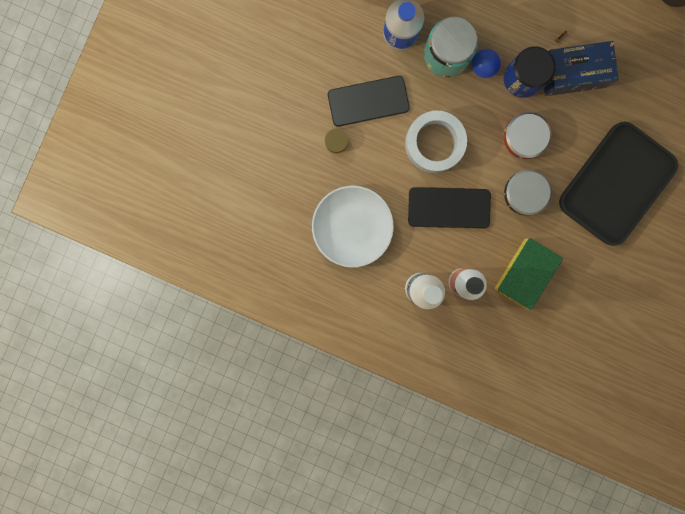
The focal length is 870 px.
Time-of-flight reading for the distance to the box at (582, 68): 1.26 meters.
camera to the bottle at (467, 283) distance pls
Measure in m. 1.2 m.
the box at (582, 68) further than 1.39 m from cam No.
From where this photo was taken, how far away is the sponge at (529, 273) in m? 1.29 m.
